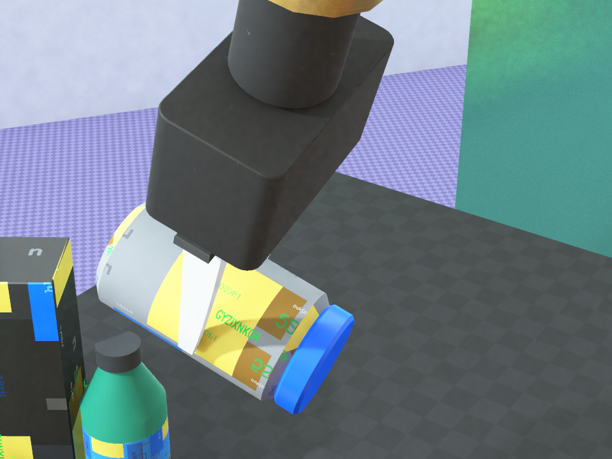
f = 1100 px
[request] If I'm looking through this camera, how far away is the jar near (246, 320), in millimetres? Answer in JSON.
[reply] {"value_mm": 557}
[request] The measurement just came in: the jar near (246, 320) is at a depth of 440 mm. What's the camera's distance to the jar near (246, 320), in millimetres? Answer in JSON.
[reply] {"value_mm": 440}
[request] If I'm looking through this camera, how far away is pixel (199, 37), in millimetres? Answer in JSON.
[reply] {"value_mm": 2705}
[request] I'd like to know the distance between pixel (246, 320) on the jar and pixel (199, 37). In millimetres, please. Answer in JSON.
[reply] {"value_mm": 2333}
